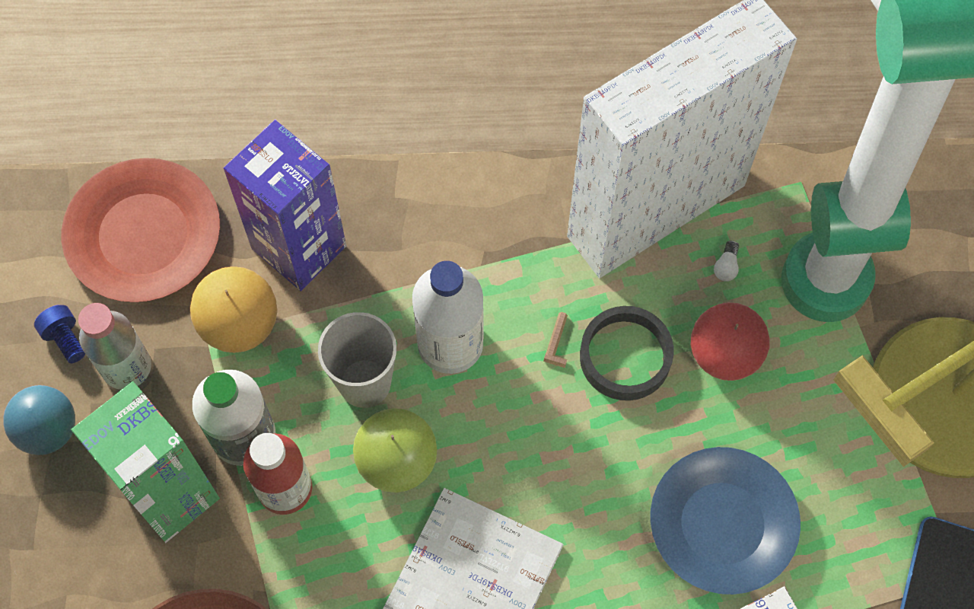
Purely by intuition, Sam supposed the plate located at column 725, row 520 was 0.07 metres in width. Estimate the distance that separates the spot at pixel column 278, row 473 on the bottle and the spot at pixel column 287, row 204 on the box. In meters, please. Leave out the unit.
0.24
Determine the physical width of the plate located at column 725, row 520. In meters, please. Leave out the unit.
0.14
